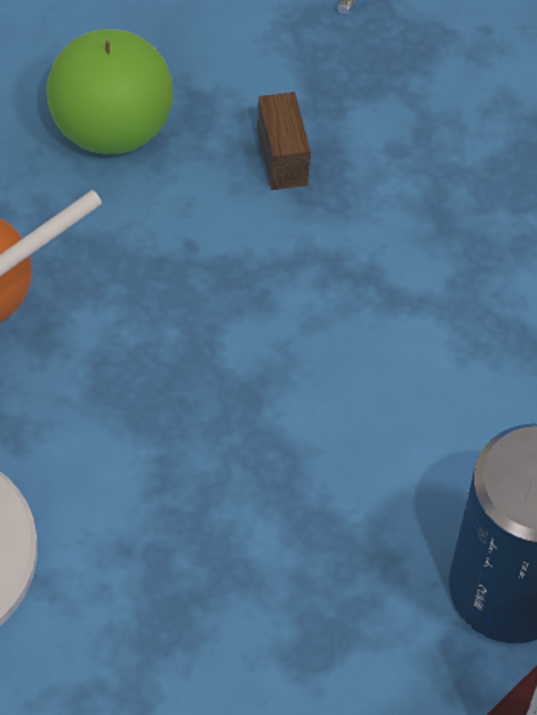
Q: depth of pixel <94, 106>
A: About 1.133 m
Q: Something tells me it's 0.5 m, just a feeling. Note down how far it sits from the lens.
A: About 1.133 m
